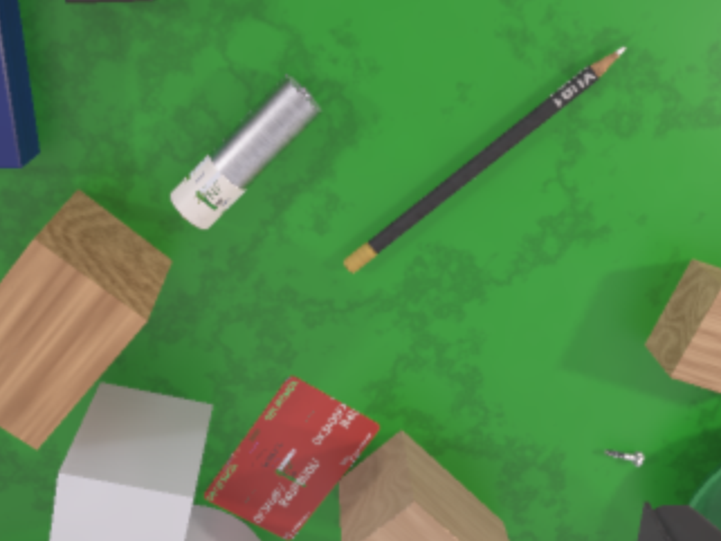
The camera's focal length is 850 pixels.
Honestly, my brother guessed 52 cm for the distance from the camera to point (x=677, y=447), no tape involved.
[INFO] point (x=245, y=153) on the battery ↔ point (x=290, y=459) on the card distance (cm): 16
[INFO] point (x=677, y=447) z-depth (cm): 44
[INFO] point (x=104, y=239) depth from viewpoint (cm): 35
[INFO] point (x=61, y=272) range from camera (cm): 32
